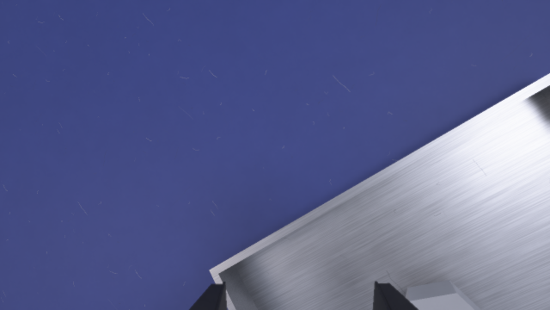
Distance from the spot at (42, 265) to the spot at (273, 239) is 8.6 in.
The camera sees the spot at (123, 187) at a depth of 10.1 in.
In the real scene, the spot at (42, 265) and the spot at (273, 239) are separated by 8.6 in, point to point.
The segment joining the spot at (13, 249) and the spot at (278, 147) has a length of 10.1 in.
